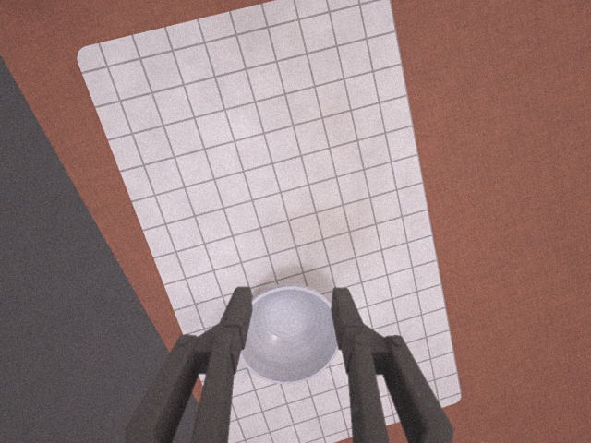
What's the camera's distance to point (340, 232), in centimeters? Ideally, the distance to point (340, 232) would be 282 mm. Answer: about 27.5cm
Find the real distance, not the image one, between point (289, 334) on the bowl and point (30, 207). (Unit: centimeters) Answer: about 155.4cm
